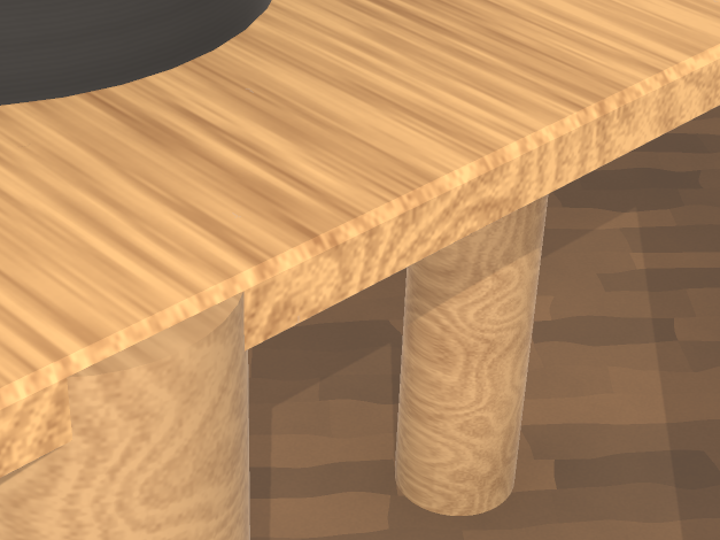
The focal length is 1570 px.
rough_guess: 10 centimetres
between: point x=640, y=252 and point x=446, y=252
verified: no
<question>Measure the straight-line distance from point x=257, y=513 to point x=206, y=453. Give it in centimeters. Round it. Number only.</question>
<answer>23</answer>
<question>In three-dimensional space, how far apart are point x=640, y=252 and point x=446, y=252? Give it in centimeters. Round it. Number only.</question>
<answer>15</answer>
